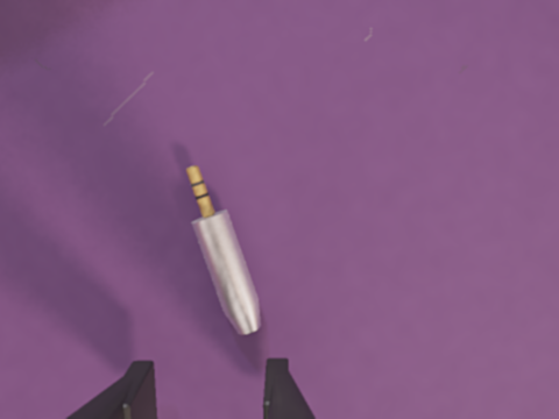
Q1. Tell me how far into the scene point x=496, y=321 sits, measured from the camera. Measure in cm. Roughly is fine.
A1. 16 centimetres.

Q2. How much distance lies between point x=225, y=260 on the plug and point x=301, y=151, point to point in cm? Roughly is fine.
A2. 4 centimetres.

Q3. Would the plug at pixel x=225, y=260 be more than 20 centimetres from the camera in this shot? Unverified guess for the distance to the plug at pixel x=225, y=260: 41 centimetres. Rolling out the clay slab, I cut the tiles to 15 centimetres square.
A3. Nope.

